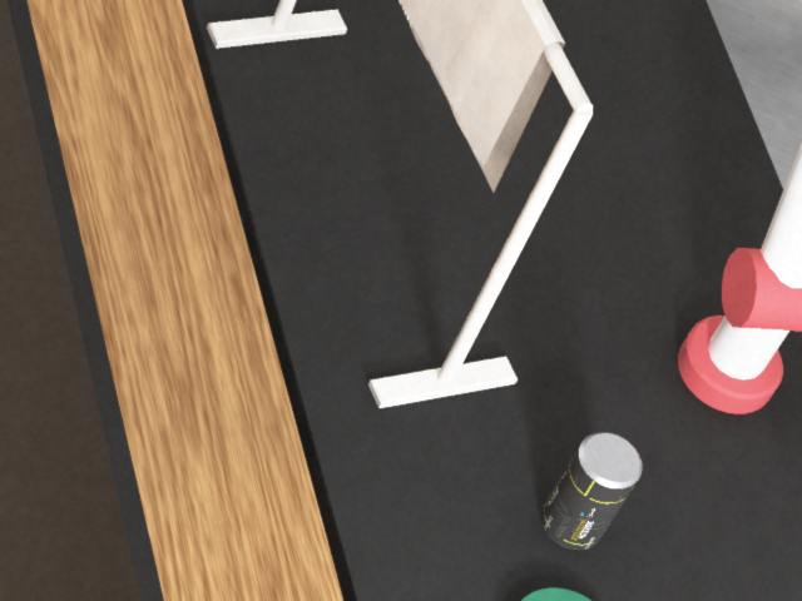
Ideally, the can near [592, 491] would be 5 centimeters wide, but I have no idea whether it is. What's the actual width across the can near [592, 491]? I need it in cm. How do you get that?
Distance ~ 270.4 cm
Endpoints: (562, 473), (619, 508)
Apparent size = sqrt((619 - 562)**2 + (508 - 473)**2) = 67 px
Focal length ~ 2750 px
Physical size = distance * apparent size / focal length = 270.4 * 67 / 2750 = 6.6 cm
